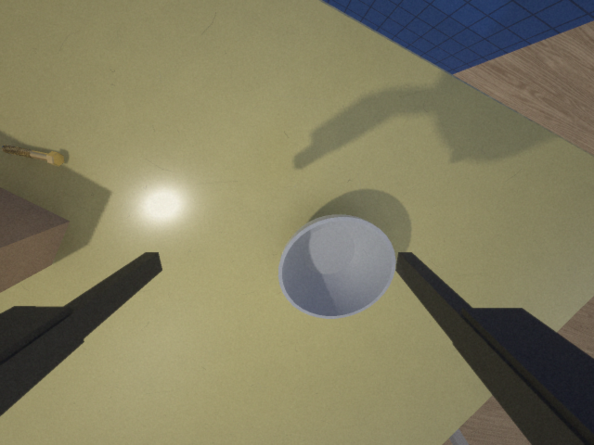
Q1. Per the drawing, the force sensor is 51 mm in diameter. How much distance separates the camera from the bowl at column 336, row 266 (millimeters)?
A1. 218

